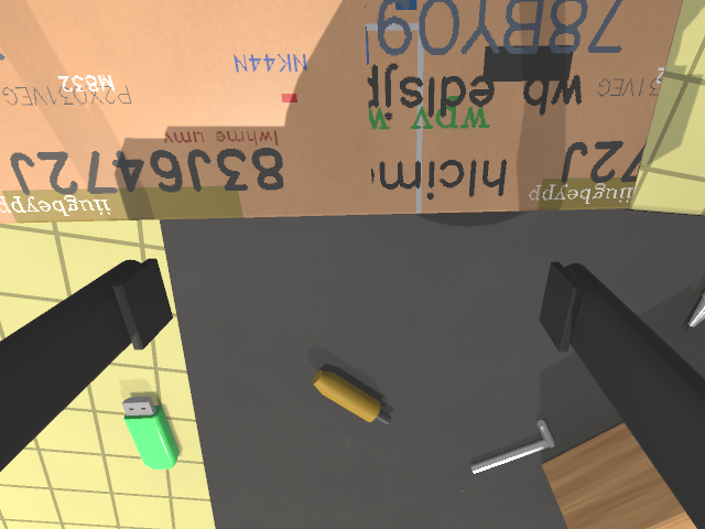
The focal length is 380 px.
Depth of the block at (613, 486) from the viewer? Approx. 7 inches.
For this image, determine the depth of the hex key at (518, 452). Approx. 9 inches.
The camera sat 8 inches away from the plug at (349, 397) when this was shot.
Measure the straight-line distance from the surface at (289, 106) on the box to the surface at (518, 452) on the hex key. Approx. 9 inches.
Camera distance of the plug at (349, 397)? 8 inches.
